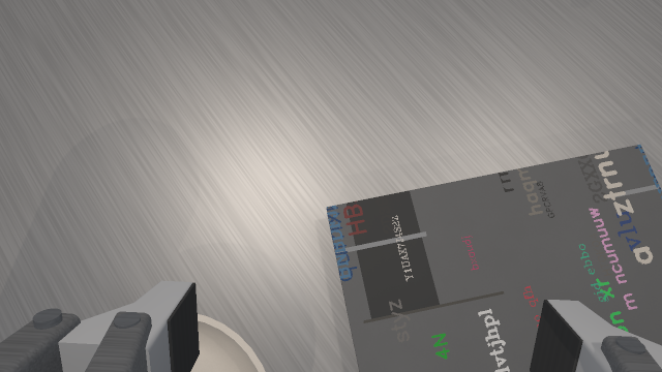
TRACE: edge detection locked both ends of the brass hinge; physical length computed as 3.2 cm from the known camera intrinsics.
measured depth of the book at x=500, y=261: 21.3 cm
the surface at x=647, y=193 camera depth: 22.1 cm
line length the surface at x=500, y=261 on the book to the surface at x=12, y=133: 29.5 cm
